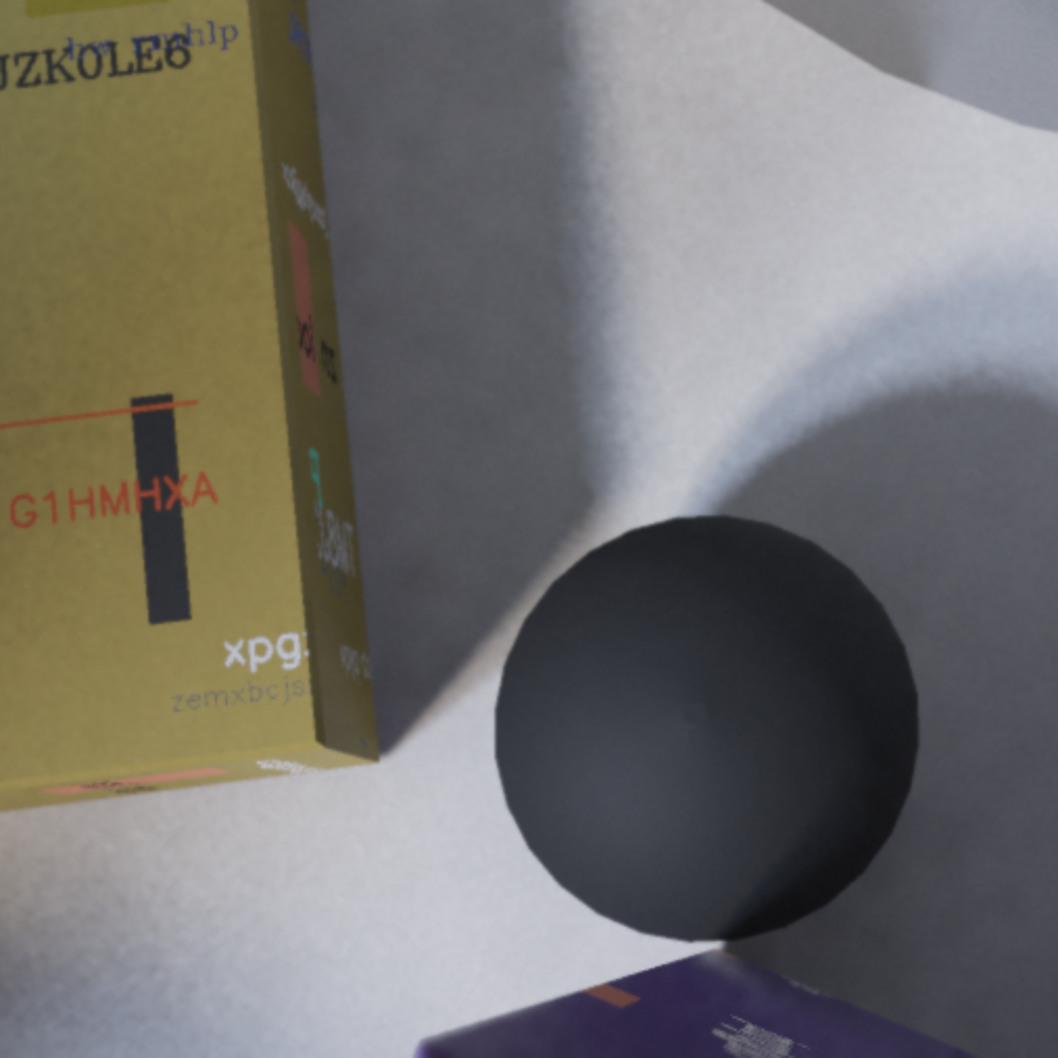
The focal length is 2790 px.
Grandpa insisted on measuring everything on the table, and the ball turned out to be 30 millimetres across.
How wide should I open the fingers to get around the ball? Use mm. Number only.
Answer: 30
